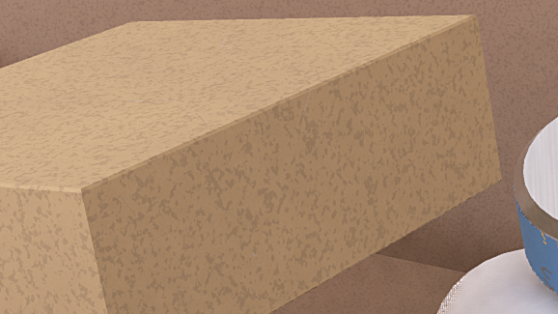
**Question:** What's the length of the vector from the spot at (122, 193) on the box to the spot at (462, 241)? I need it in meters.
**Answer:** They're about 0.332 metres apart.

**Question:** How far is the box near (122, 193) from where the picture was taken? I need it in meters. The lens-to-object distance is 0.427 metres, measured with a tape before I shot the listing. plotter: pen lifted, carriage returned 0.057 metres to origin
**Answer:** According to the information above, 0.427 metres.

